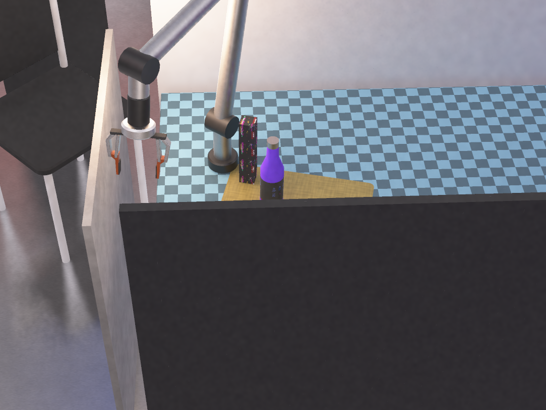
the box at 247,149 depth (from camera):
2.4 m.
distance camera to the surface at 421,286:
1.8 m.
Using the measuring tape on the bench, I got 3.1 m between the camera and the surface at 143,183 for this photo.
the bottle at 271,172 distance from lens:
2.1 m.
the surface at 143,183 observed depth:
3.1 m.
